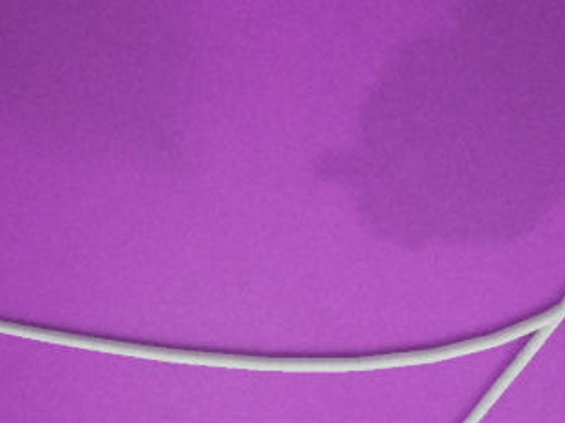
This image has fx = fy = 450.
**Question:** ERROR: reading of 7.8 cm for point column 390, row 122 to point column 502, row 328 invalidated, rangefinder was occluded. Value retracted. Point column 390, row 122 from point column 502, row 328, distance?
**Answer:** 10.8 cm

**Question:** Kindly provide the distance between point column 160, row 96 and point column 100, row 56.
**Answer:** 3.5 cm

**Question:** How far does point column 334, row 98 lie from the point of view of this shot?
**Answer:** 17.5 cm

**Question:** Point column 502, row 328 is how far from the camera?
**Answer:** 18.6 cm

